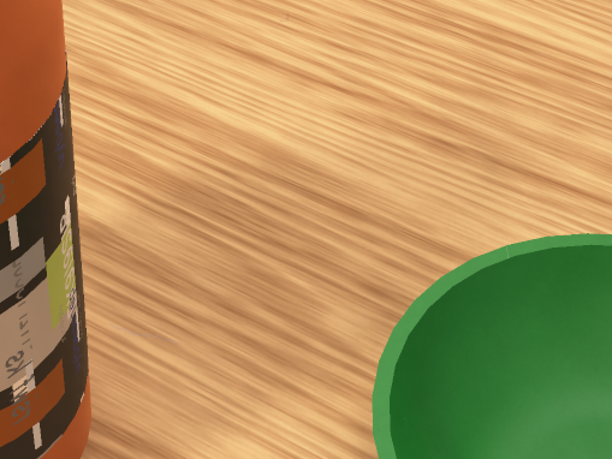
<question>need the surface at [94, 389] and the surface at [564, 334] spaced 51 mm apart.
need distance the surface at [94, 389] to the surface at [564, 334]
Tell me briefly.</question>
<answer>Between the surface at [94, 389] and the surface at [564, 334], the distance is 93 mm.</answer>
